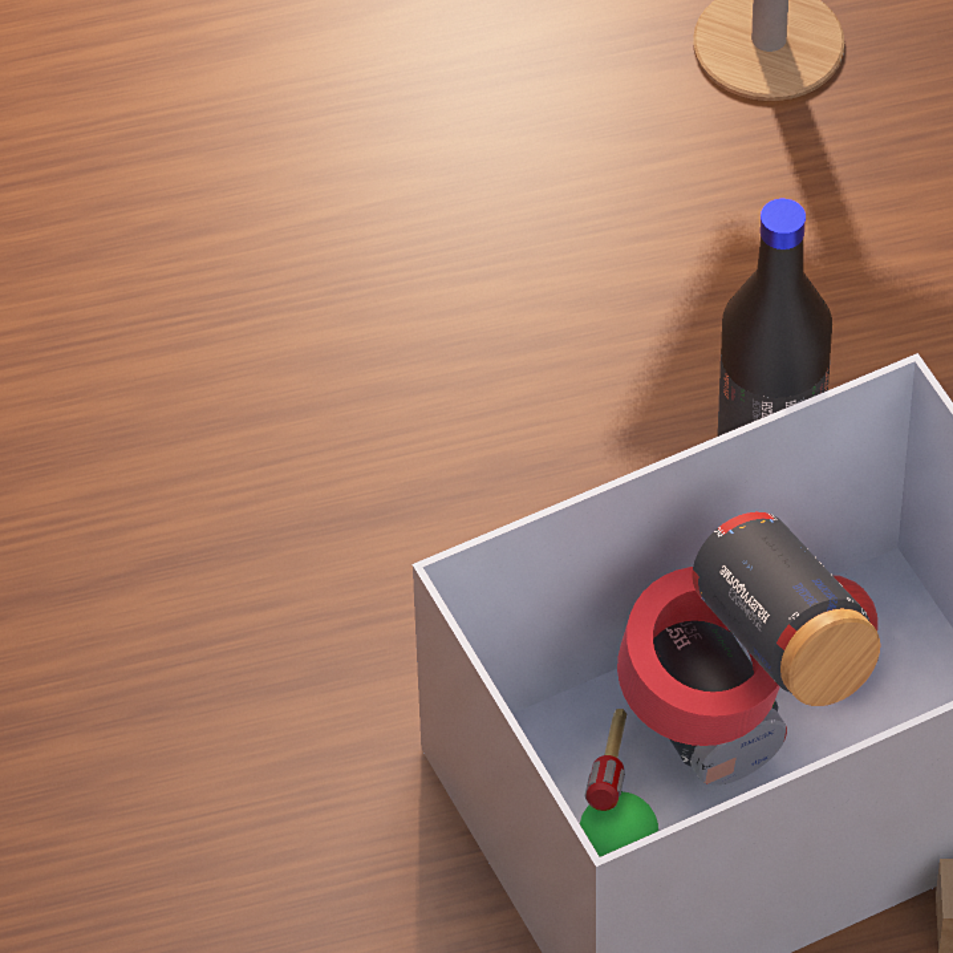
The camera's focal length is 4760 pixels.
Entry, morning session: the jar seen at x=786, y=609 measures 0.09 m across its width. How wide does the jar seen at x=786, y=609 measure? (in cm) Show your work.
Physical size = 9.0 cm (as stated)
No estimate is needed, so the answer is 9.0 cm.
